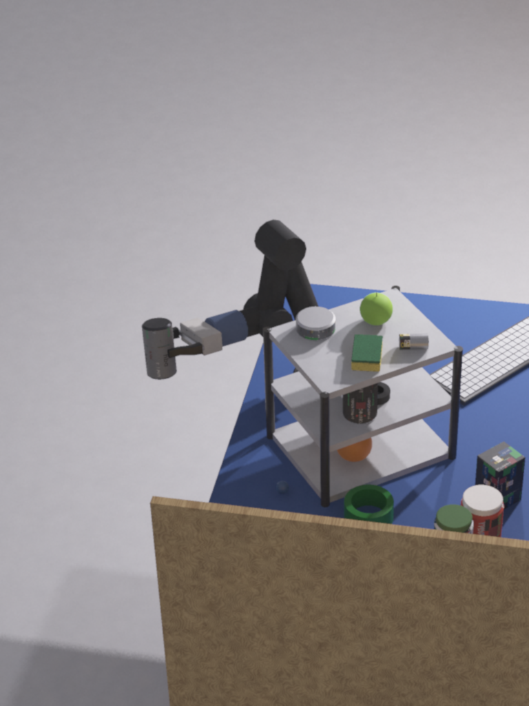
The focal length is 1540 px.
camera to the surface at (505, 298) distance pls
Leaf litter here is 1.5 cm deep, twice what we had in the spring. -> 542 cm
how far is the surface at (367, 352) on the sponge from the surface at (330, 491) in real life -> 33 cm
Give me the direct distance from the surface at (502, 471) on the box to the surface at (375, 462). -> 31 cm
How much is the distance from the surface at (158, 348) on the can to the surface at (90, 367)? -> 189 cm
